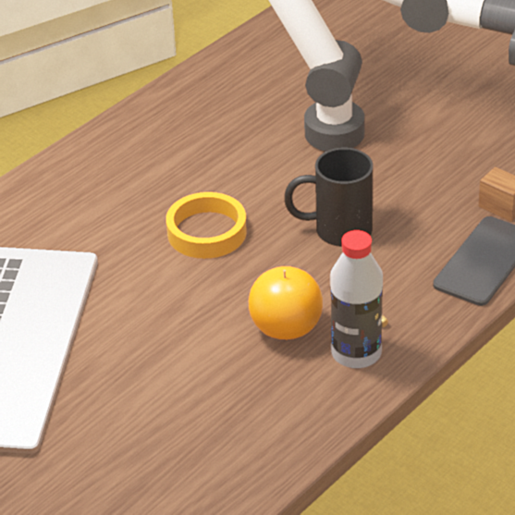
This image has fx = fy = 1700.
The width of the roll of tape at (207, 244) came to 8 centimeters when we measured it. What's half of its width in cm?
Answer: 4
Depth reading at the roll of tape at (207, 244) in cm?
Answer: 171
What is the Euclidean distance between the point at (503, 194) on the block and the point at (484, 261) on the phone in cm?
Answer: 8
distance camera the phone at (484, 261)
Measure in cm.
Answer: 171
